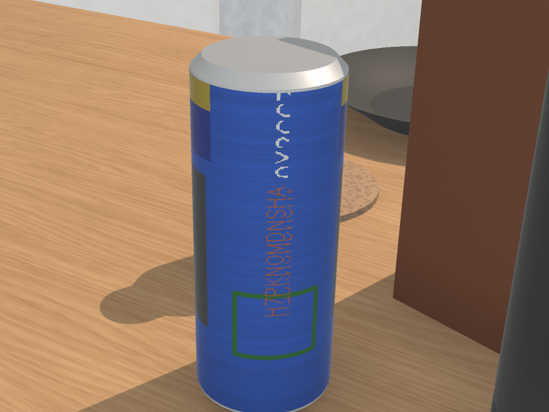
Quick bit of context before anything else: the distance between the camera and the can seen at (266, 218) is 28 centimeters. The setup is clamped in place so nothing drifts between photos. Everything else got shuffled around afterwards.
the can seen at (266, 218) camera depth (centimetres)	28
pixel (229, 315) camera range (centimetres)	30.1
